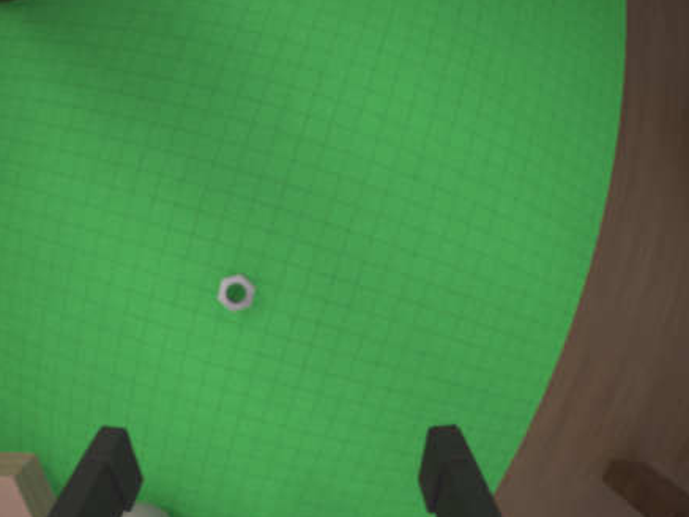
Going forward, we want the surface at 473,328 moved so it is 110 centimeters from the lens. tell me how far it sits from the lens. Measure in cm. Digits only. 21.8
